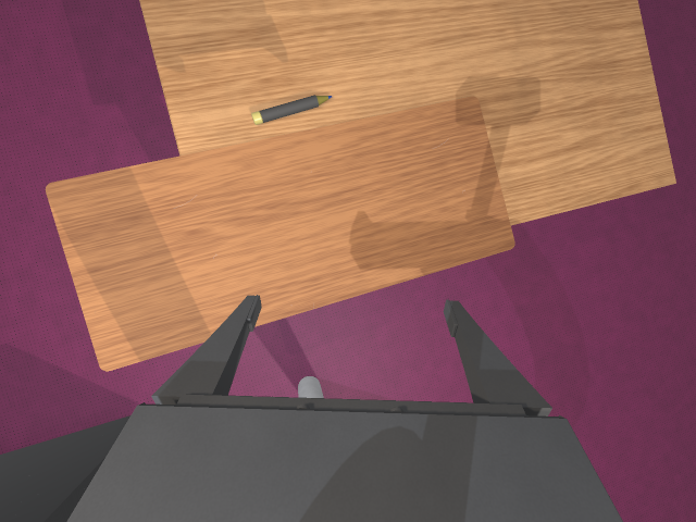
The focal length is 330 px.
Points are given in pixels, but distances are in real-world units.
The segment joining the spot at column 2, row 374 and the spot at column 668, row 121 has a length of 304.2 cm.
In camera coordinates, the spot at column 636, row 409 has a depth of 160.6 cm.
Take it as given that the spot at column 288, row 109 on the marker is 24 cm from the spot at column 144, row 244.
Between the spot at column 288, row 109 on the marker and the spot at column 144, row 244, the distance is 24 cm.
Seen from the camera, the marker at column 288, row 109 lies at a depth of 41.4 cm.
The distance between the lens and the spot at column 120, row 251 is 39 cm.
